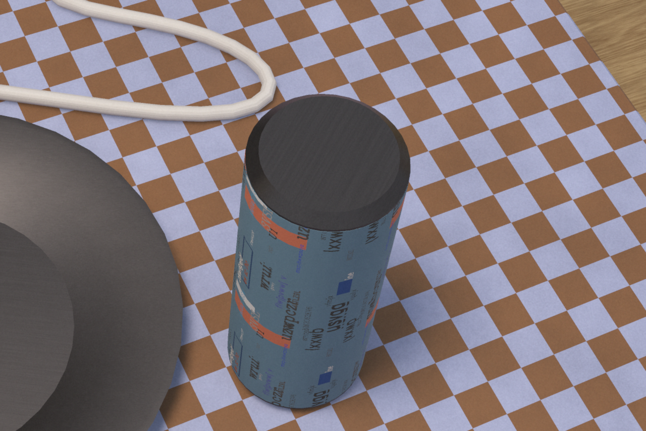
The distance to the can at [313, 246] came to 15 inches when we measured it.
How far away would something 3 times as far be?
45 inches
